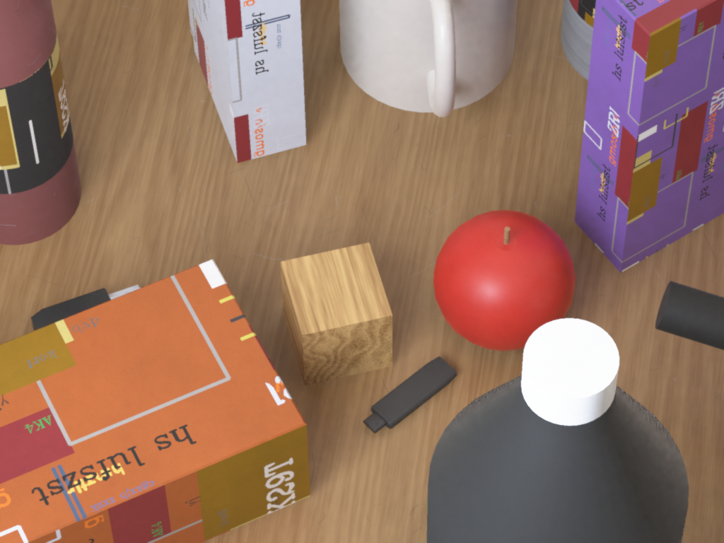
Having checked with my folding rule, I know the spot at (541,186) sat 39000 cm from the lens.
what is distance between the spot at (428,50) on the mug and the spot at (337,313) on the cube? ~15.1 cm
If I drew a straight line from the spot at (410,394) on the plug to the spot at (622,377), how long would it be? ~9.7 cm
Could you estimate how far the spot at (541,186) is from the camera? Roughly 125.2 cm. The 39000 cm figure must have the wrong number or unit.
